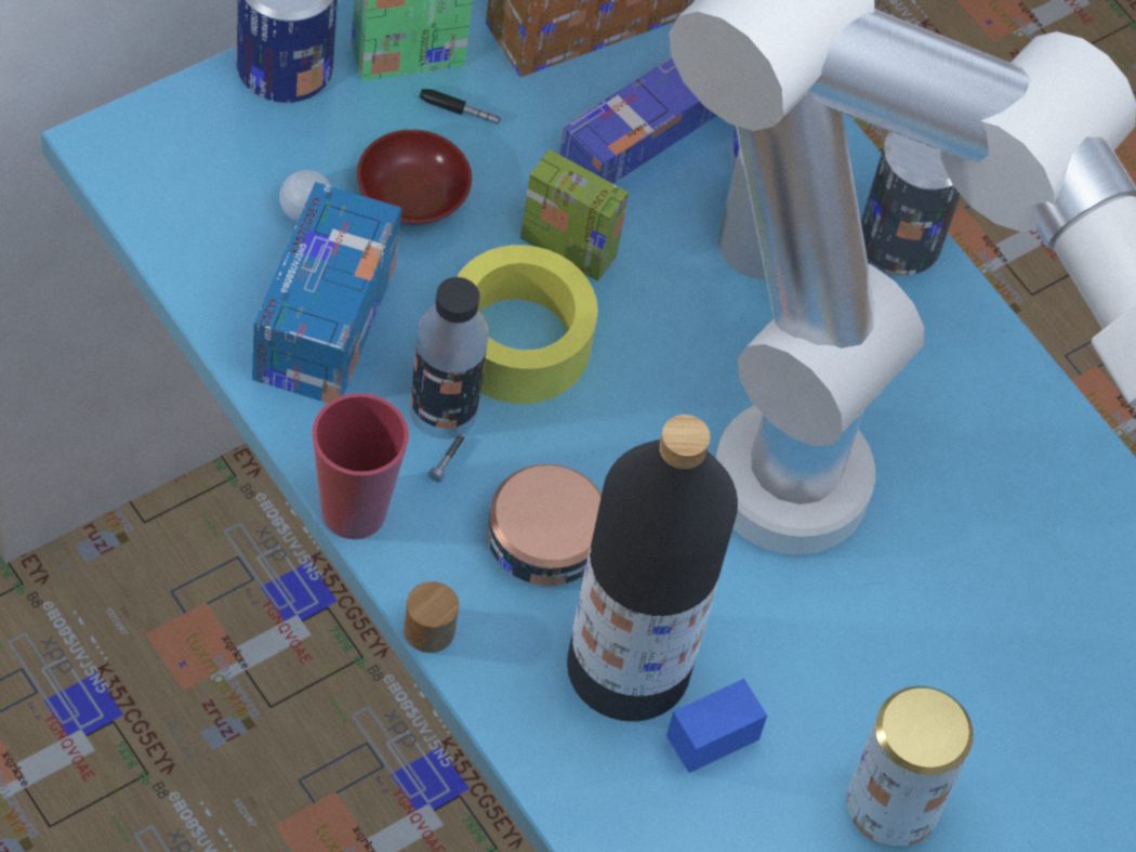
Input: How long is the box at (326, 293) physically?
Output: 0.15 m
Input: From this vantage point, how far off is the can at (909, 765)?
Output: 2.15 m
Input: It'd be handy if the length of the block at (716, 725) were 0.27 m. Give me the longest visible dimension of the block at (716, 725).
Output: 0.07 m
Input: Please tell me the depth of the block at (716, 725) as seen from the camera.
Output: 2.24 m
